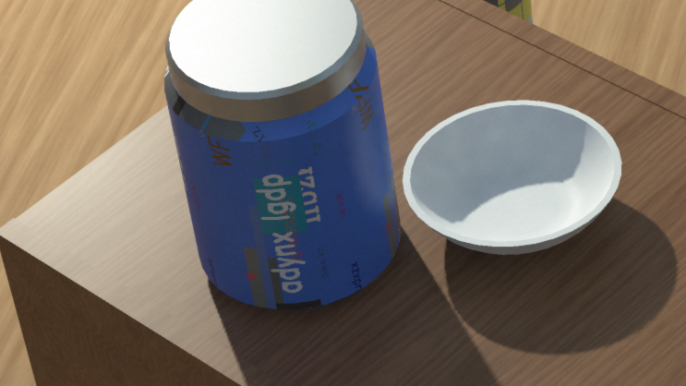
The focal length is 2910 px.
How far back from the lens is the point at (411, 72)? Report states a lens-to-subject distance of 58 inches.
58 inches
